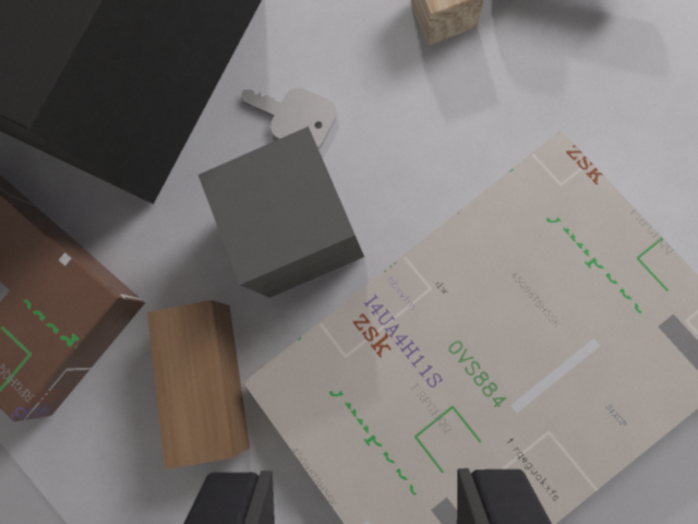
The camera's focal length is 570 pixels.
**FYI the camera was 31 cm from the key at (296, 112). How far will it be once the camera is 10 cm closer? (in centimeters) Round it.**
21 cm

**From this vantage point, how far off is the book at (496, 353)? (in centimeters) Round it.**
26 cm

